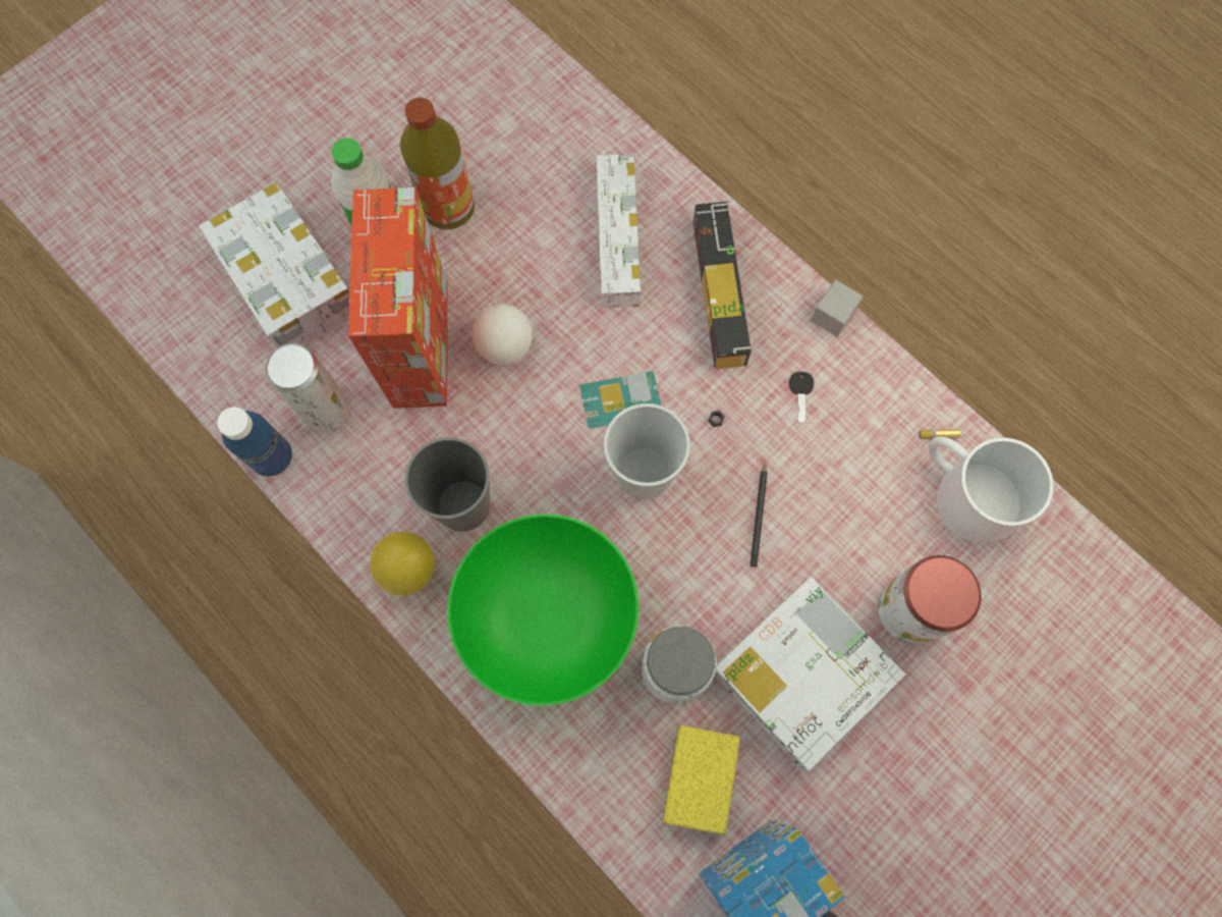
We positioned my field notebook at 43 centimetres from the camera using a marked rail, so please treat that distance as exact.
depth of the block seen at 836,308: 114 centimetres.
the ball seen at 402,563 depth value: 103 centimetres.
